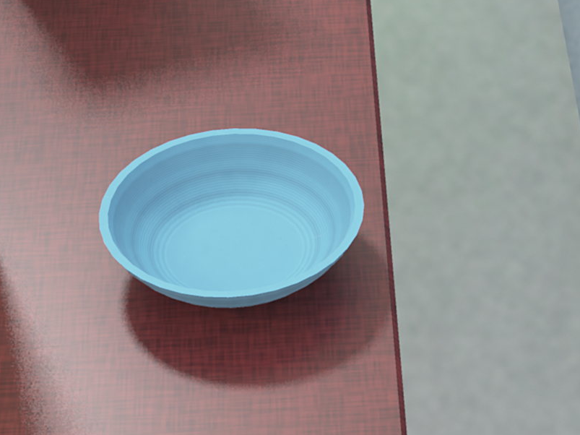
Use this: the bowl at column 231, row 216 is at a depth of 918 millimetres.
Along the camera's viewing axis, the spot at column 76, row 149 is 959 millimetres out.
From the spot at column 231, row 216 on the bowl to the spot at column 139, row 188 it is 35 millimetres.
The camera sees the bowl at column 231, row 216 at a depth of 918 millimetres.
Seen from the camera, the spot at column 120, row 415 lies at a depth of 847 millimetres.
